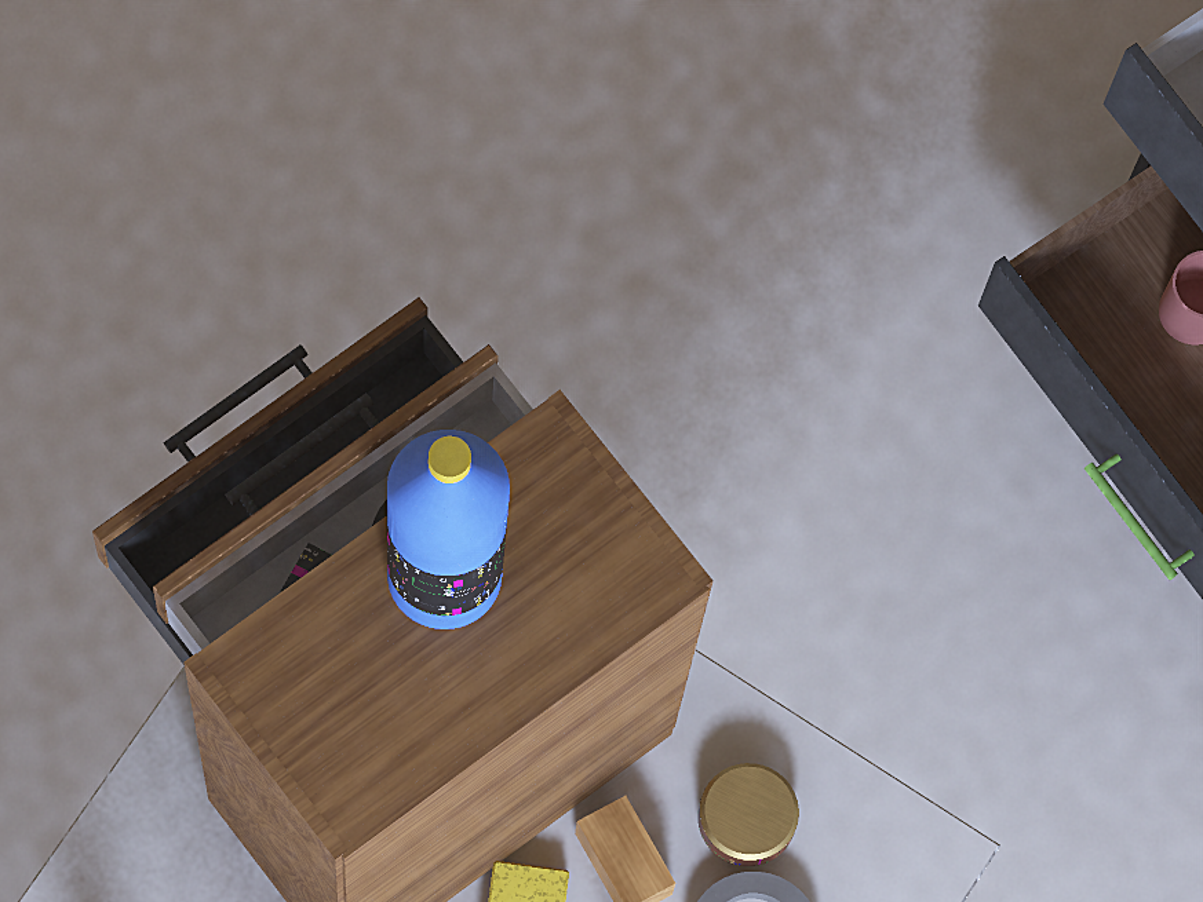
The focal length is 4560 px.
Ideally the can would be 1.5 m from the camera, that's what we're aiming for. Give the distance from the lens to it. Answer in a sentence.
The distance between the lens and the can is 3.9 m.
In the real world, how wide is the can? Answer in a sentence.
For the can, the width is 0.08 m.
